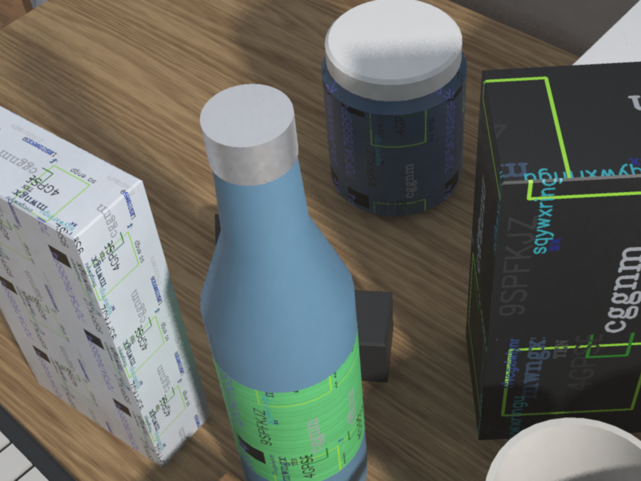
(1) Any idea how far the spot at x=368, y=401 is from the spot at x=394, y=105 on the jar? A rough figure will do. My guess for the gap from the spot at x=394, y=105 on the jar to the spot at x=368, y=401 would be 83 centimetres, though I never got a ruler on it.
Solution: approximately 16 centimetres
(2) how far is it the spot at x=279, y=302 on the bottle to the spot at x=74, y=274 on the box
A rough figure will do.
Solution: approximately 9 centimetres
